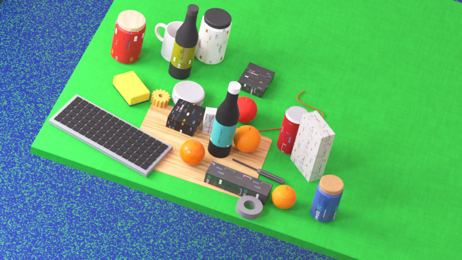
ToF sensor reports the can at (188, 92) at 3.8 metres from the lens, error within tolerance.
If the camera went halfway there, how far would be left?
1.9 metres
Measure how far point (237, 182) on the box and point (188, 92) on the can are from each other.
0.26 metres
